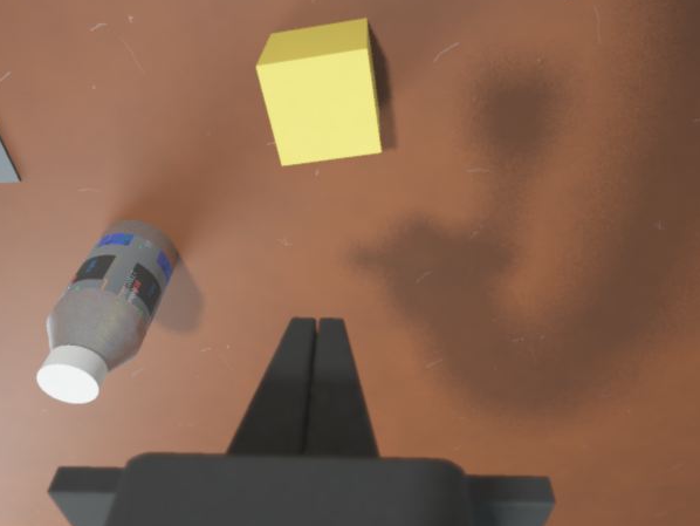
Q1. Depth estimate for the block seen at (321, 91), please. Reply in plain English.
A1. The distance between the lens and the block seen at (321, 91) is 0.249m.

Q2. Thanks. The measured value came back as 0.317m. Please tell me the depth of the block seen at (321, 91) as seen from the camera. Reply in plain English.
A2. The camera is separated from the block seen at (321, 91) by 0.317m.

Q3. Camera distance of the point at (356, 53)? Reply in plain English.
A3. The point at (356, 53) sits 0.303m from the camera.

